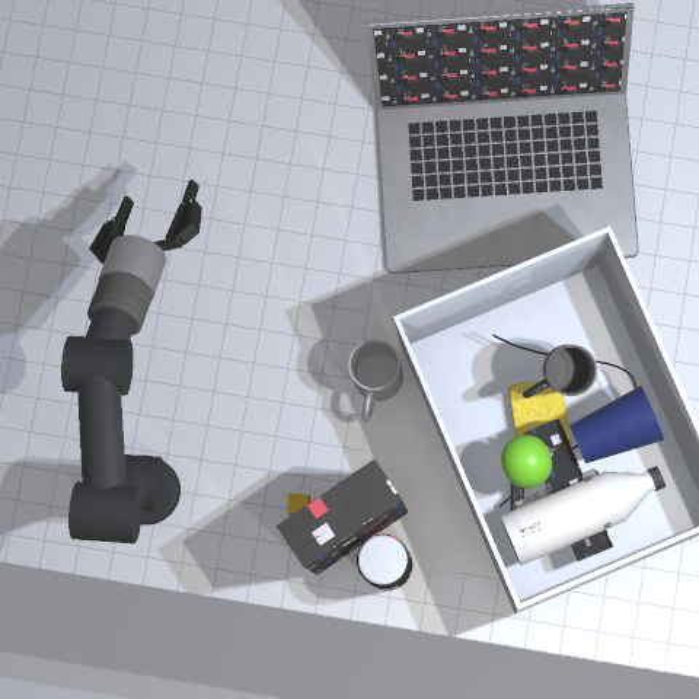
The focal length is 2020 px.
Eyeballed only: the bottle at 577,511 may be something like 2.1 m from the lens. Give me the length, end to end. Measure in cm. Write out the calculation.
Depth ≈ 258.4 cm
Endpoints: (509, 541), (662, 475)
Span in pixels = √((662 - 509)² + (541 - 475)²) = 167 px
Real span = depth · span in pixels / focal length = 258.4 · 167 / 2020 = 21.4 cm
